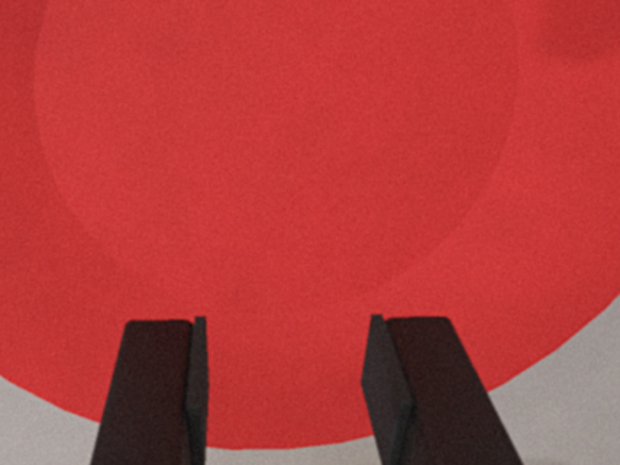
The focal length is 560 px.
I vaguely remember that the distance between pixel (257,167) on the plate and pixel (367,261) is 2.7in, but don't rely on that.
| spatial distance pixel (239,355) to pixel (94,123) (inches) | 3.7 |
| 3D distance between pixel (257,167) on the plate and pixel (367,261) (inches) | 2 |
